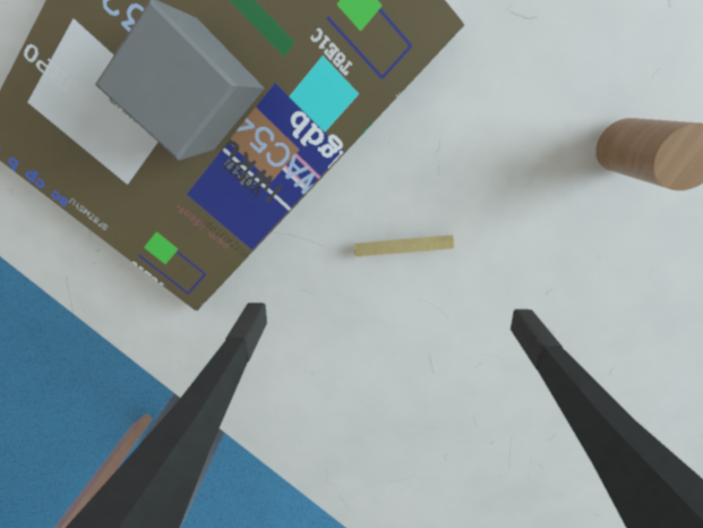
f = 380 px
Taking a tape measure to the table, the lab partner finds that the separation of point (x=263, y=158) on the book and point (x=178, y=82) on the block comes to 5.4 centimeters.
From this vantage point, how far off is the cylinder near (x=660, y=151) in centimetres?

15.1

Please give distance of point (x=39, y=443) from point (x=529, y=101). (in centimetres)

209.7

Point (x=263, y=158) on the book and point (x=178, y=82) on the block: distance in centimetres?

5.4

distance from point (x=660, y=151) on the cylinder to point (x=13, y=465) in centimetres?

232.1

